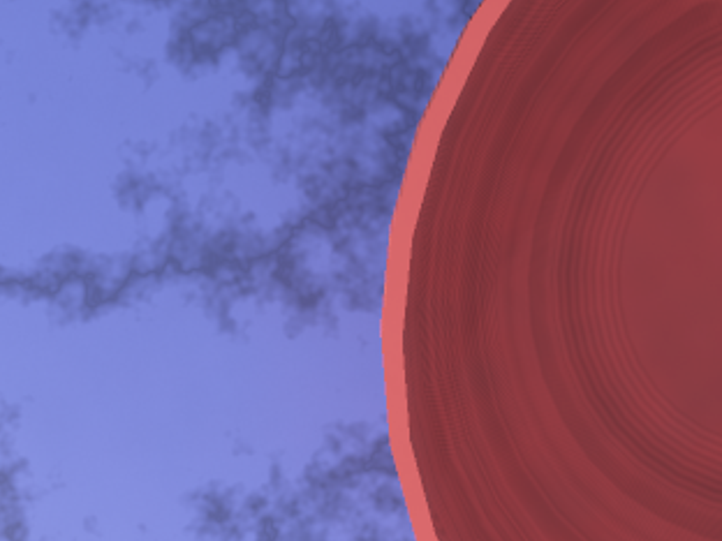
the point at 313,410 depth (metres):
0.25
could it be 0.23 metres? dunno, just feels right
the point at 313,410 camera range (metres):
0.25
